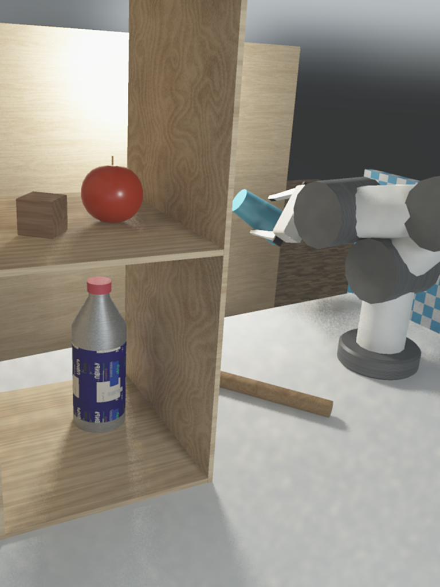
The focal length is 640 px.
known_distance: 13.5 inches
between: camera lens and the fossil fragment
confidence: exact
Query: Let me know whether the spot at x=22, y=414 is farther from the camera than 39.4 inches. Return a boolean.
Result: False
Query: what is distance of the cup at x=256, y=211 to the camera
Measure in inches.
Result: Roughly 48.9 inches from the viewpoint.
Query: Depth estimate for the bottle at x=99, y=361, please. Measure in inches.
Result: Approximately 31.4 inches.
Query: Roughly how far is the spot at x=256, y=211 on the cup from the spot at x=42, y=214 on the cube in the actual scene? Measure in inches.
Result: About 25.6 inches apart.
